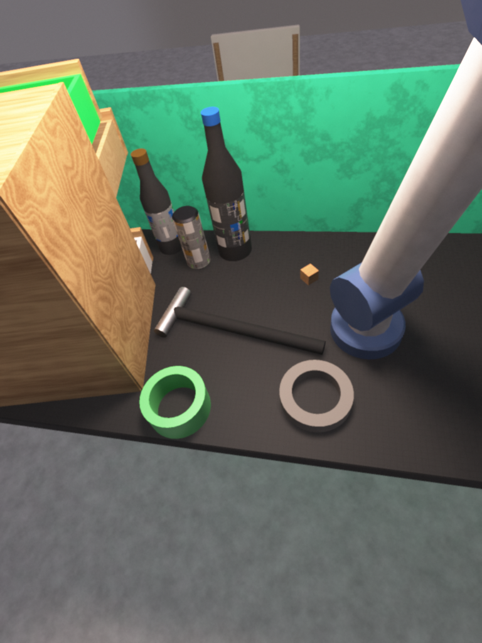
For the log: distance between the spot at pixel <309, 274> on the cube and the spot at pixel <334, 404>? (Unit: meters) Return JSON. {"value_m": 0.265}
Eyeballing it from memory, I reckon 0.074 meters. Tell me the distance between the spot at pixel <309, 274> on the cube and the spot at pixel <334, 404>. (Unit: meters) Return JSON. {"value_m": 0.265}
